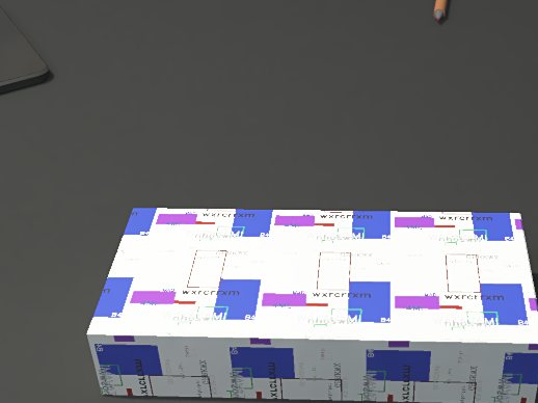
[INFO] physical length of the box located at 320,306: 7 in
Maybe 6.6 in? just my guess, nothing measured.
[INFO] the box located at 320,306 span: 7 in
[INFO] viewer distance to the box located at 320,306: 14.8 in
